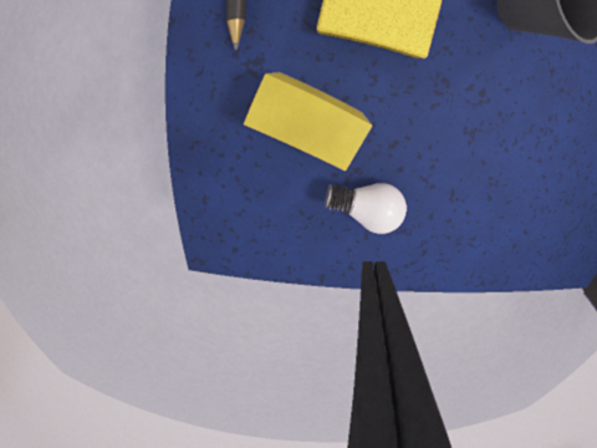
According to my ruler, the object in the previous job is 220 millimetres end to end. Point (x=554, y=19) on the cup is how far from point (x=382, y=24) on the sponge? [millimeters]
144
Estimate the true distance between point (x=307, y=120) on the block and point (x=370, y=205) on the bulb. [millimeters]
103
